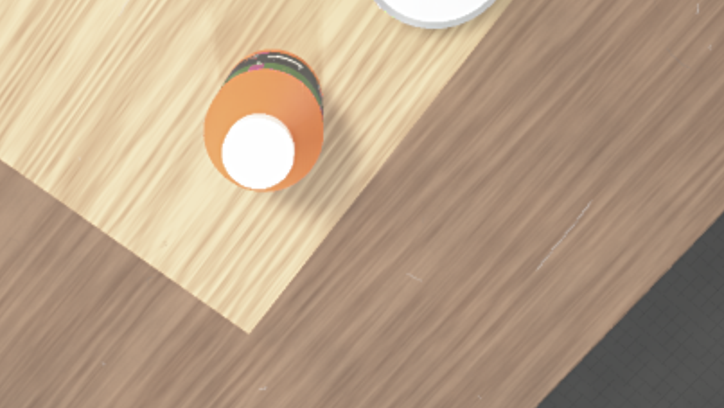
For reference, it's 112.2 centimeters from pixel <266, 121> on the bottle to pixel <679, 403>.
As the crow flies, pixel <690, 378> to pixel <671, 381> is 2.6 centimeters.
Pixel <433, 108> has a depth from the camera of 61.7 centimeters.
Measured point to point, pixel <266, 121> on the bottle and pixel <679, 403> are 112.2 centimeters apart.
